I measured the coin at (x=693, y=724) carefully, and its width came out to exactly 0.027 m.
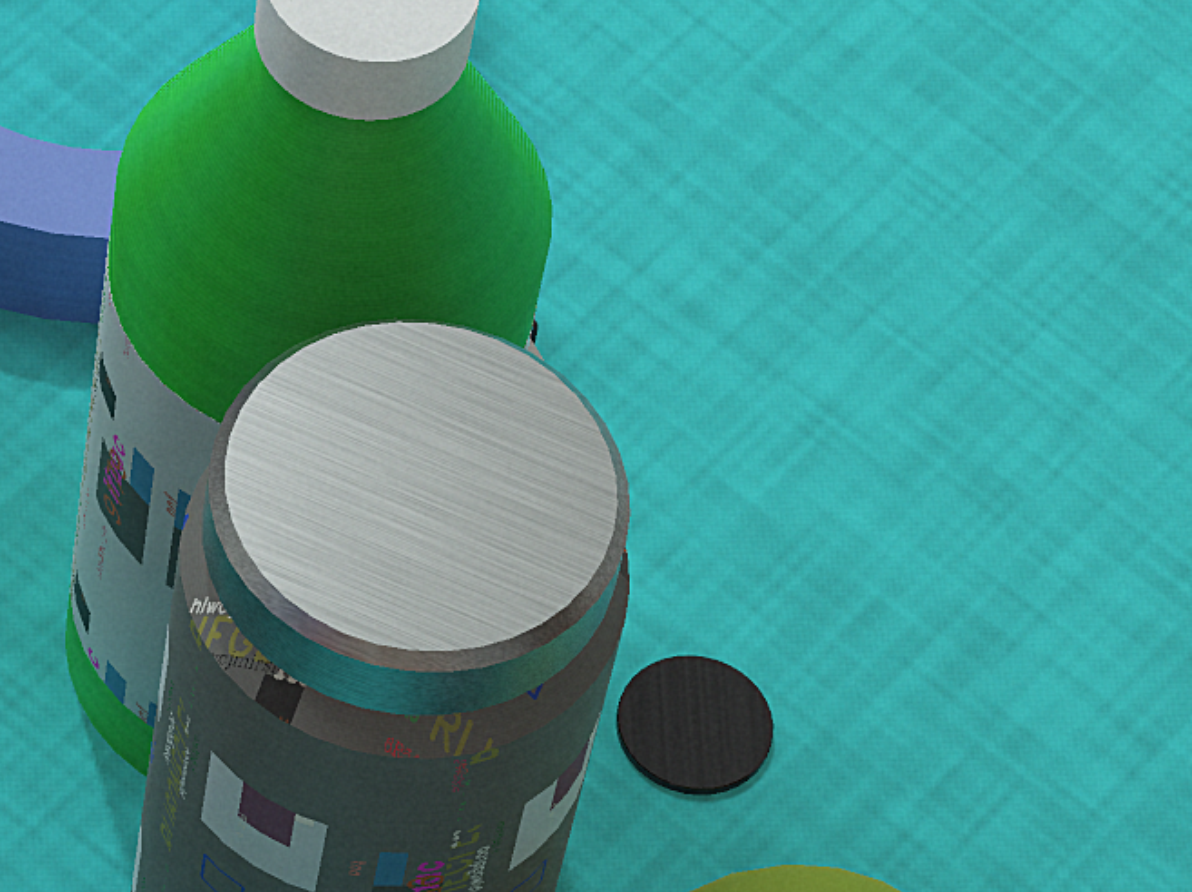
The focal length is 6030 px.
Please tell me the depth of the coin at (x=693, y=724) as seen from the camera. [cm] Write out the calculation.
True span = 2.7 cm (as stated)
Opposite edges: (620, 706), (769, 743)
Apparent span = √((769 − 620)² + (743 − 706)²) = 154 px
Distance = focal length × true span ÷ apparent span = 6030 × 2.7 ÷ 154 = 105.7 cm
